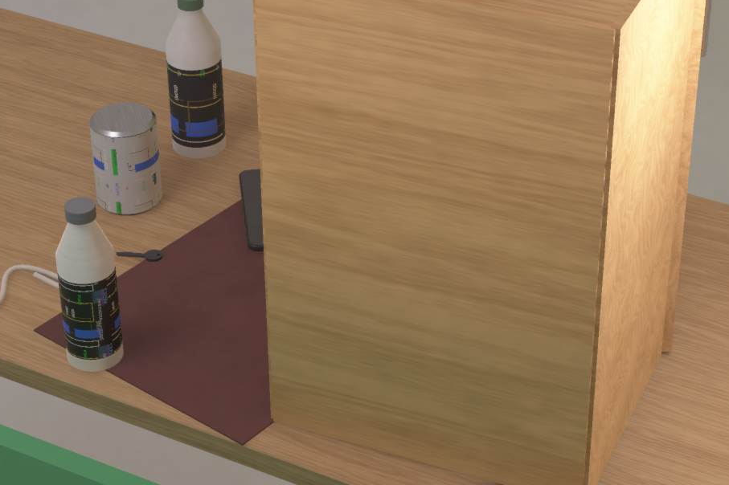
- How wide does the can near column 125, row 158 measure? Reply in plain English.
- Something like 7 centimeters.
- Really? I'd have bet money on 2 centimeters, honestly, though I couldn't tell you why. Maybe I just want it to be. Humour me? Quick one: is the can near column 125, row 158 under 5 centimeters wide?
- no
